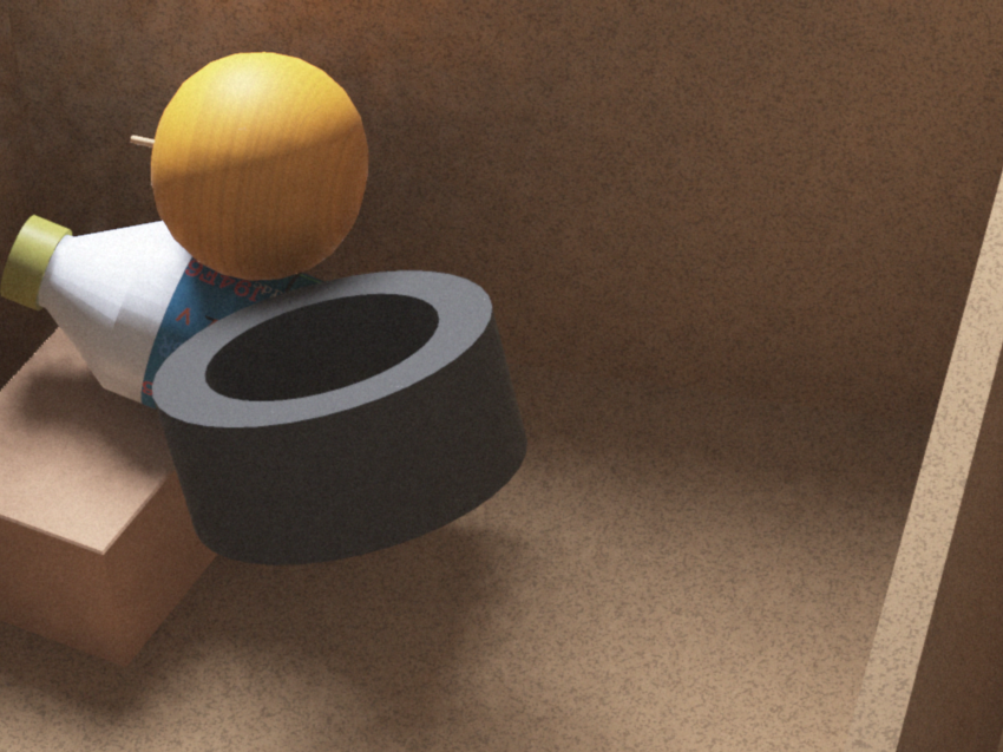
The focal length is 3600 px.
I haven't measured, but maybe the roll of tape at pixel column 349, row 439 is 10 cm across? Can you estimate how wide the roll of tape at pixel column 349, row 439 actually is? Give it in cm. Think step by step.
Depth ≈ 112.4 cm
Edges: (174, 463), (509, 373)
Size in the image = √((509 - 174)² + (463 - 373)²) = 347 px
Real size = depth · size in the image / focal length = 112.4 · 347 / 3600 = 10.8 cm
